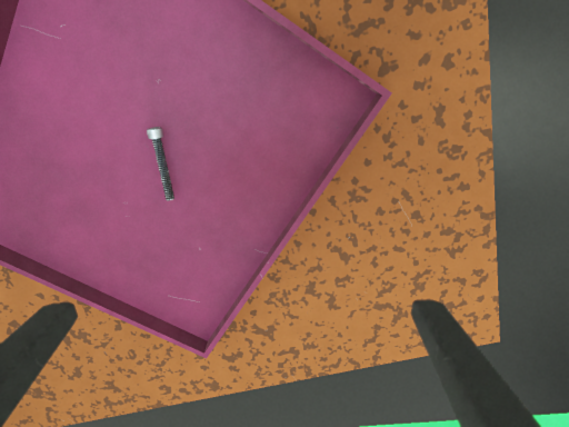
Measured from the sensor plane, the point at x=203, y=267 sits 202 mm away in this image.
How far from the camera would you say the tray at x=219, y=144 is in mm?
The depth is 175 mm.
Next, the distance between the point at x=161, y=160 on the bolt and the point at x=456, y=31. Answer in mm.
It comes to 151 mm.
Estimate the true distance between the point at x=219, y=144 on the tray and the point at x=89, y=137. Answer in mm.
I get 65 mm.
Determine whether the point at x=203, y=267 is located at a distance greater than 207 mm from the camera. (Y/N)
N
